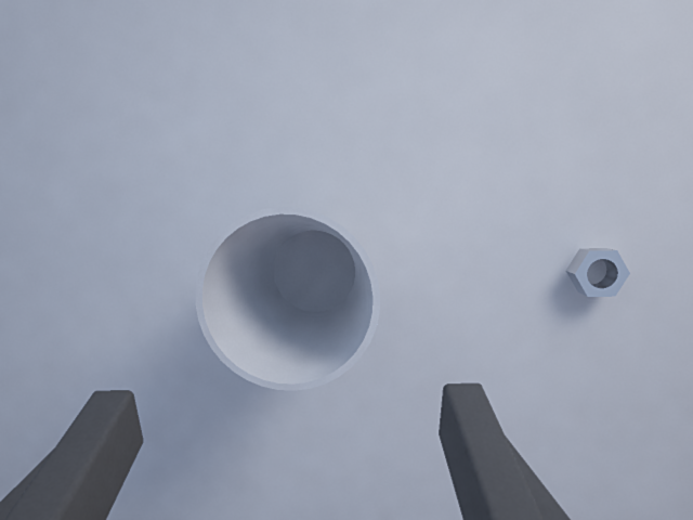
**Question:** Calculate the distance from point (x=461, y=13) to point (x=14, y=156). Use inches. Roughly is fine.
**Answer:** 11 inches

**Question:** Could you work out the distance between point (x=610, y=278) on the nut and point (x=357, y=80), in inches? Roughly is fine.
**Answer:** 7 inches

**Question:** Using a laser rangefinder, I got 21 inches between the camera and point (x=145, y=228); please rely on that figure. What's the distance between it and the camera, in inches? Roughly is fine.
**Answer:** 21 inches

